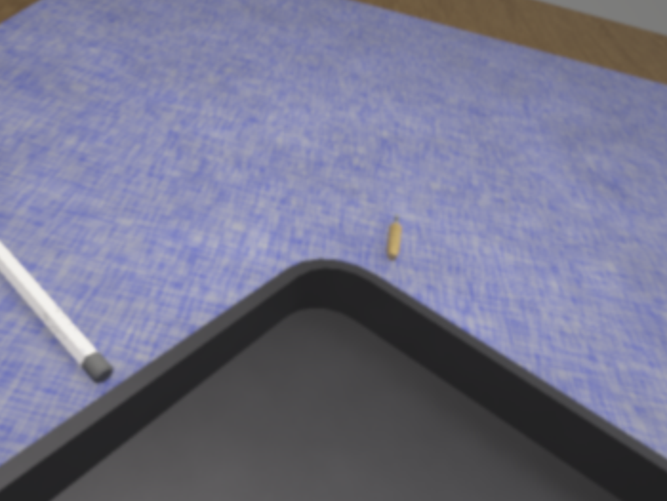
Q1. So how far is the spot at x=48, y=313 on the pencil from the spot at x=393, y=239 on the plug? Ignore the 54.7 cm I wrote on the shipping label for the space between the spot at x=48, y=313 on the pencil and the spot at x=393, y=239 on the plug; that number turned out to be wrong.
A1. 18.4 cm

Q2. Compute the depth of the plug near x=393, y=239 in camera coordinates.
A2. 35 cm

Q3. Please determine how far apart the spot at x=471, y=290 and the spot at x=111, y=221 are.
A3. 19.6 cm

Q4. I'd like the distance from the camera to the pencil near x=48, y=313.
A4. 24.7 cm

